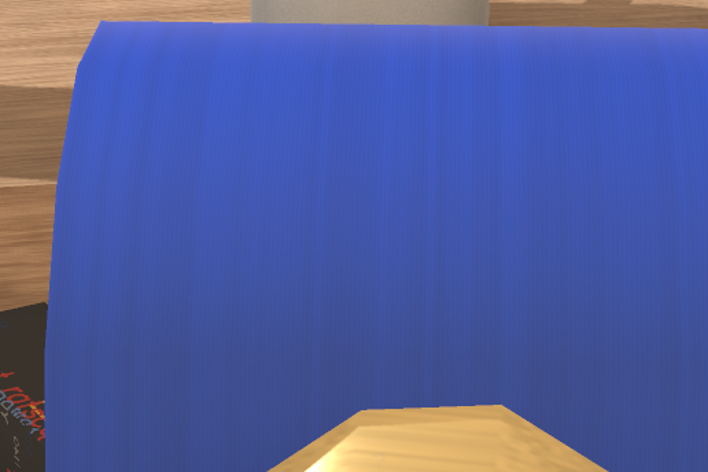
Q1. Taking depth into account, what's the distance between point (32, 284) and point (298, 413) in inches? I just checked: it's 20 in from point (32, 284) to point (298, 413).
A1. 20

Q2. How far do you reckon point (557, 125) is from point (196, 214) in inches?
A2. 1.5

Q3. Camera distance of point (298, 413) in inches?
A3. 8.6

